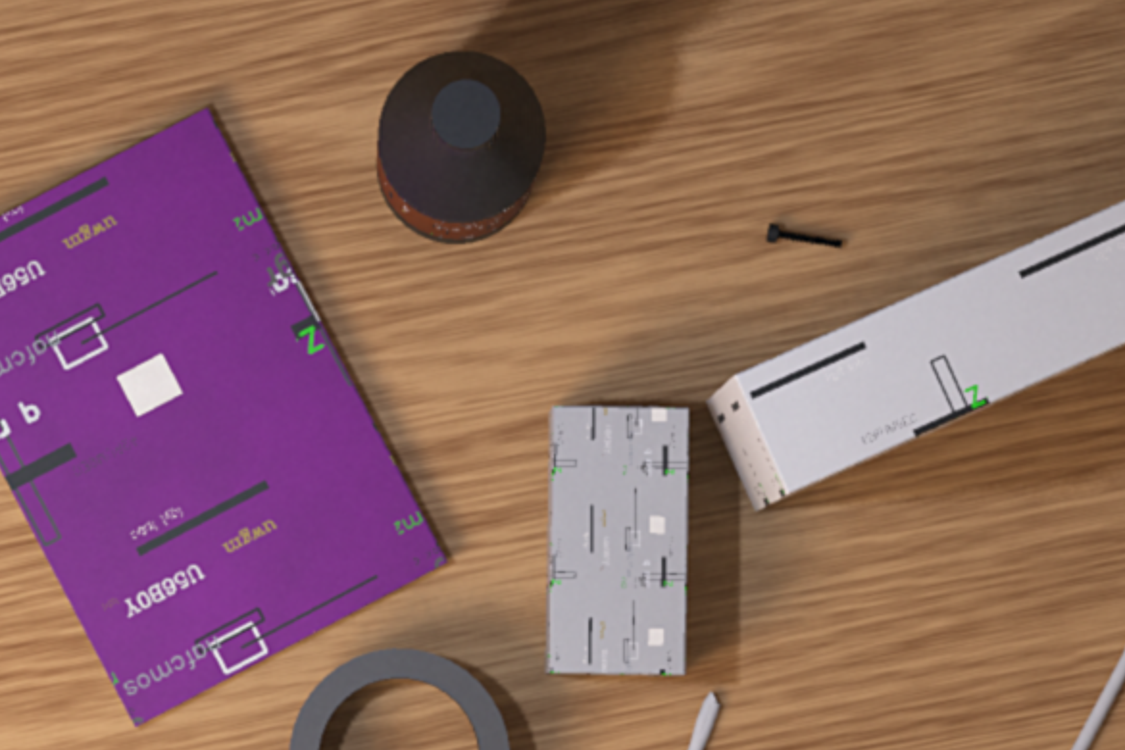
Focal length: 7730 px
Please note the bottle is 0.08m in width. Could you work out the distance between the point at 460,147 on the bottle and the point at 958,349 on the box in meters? Roughly 0.25m.
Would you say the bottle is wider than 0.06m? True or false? True.
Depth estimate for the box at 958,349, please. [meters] Roughly 3.61m.
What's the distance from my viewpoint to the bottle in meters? Roughly 3.59m.
